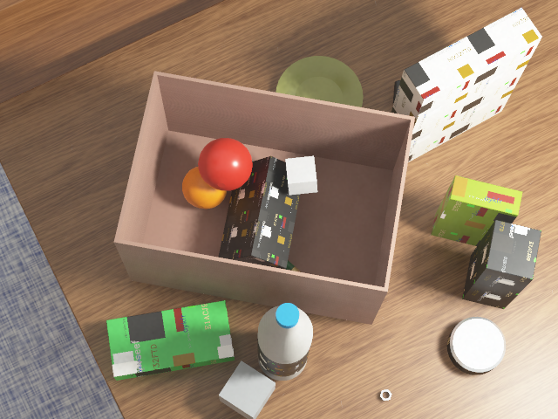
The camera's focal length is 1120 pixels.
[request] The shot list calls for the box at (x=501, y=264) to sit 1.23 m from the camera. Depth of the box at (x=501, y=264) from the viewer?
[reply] About 1.56 m from the camera.
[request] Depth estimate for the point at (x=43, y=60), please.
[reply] The camera is 1.89 m from the point at (x=43, y=60).
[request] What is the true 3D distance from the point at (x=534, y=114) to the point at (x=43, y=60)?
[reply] 0.83 m
